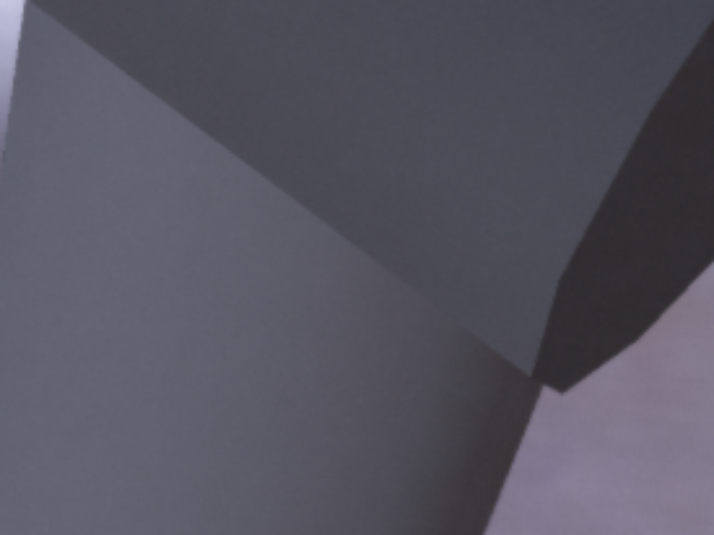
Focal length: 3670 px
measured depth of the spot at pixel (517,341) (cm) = 34.7
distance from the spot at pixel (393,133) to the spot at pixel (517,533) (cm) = 78.3
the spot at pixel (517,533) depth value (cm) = 111.1
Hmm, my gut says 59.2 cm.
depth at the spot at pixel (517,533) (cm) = 111.1
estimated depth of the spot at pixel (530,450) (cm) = 101
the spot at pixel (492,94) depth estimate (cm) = 32.7
